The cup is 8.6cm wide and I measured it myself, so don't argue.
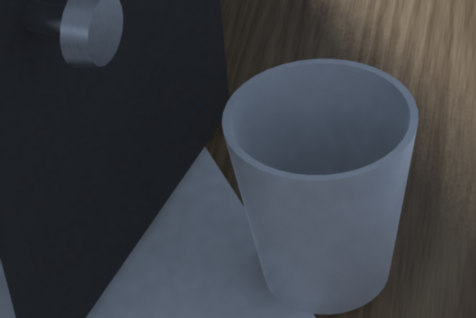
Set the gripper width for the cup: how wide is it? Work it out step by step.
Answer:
True span ≈ 8.6 cm (as stated)
So the width is 8.6 cm.
